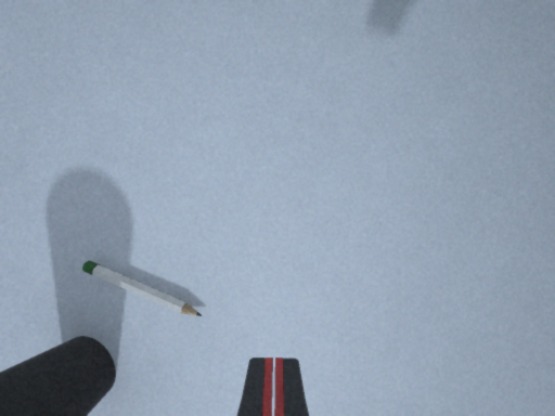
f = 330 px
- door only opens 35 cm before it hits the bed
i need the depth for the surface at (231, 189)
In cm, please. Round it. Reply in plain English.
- Measured from the camera, the surface at (231, 189) is 21 cm away.
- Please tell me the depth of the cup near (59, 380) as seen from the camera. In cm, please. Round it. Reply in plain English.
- The cup near (59, 380) sits 21 cm from the camera.
